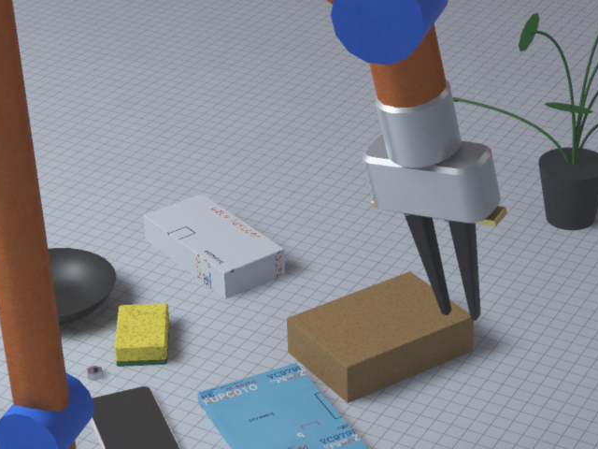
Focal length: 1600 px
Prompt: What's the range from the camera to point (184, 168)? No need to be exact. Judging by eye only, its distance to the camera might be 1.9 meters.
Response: 2.2 meters

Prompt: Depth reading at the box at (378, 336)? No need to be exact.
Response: 1.8 meters

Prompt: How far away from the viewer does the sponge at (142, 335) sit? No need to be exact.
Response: 1.8 meters

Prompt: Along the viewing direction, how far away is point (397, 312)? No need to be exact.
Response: 1.8 meters

